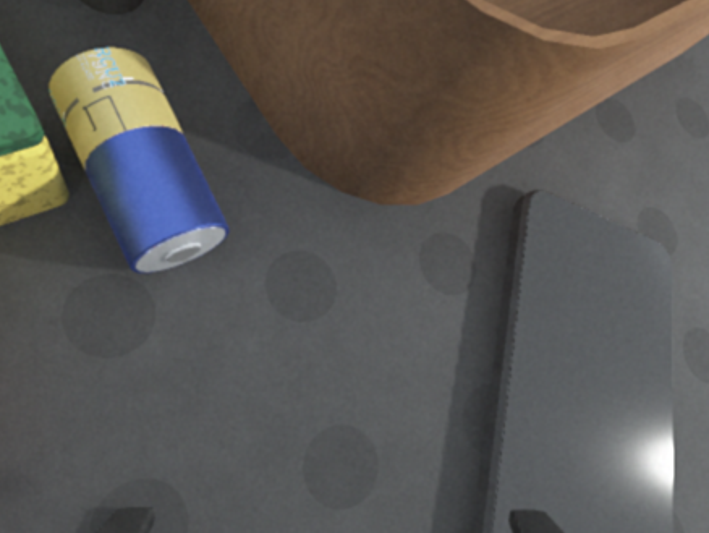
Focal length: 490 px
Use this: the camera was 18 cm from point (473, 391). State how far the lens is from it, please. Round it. You said it's 18 cm.
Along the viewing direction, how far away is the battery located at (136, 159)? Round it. Depth: 13 cm.
